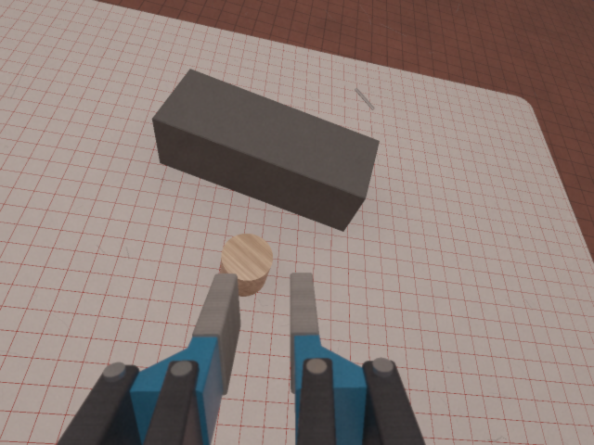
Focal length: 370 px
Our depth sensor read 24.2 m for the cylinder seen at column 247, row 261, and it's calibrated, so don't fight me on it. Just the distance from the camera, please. I think there's been a mix-up: it looks like 24.2 cm, not 24.2 m.
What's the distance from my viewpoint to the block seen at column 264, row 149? about 26.7 cm
